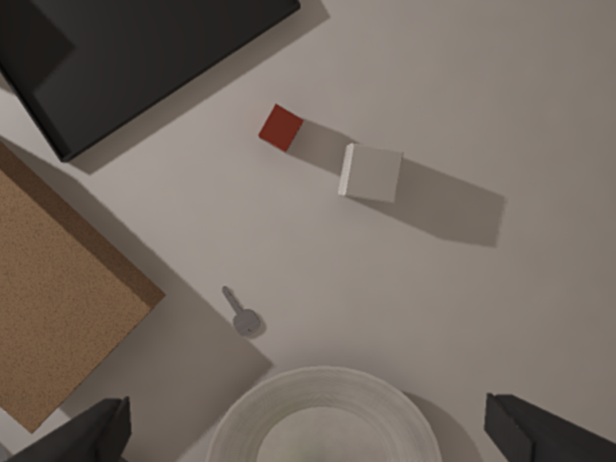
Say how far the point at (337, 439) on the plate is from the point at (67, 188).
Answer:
336 millimetres
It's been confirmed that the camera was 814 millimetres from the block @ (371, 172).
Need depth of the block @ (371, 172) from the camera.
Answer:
814 millimetres
